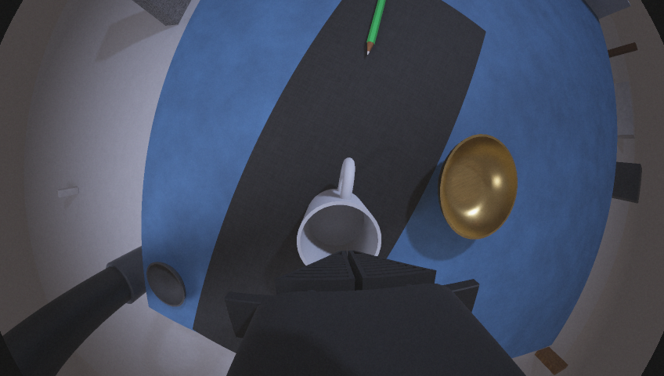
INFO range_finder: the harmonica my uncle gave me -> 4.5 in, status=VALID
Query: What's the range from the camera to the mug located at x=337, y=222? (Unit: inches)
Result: 10.5 in.
